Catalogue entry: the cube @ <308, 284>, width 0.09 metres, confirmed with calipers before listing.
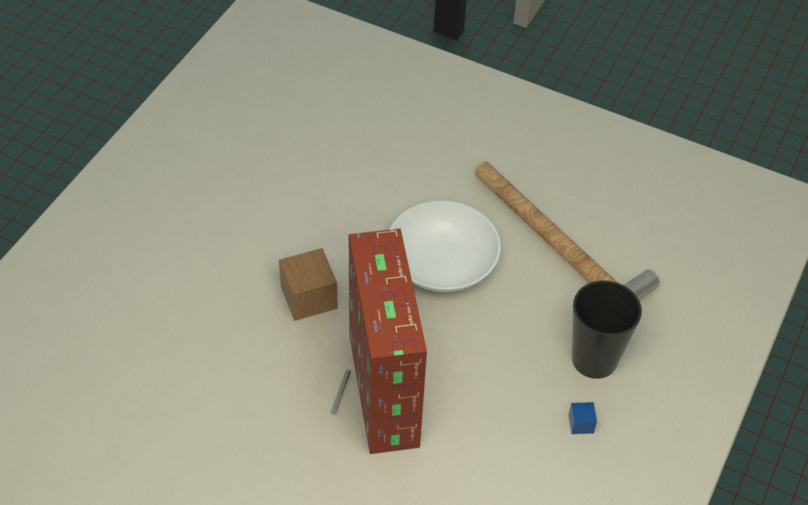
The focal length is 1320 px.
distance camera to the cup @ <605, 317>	2.18 metres
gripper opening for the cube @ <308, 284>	0.09 metres
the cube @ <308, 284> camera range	2.19 metres
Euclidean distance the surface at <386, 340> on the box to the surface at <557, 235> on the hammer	0.55 metres
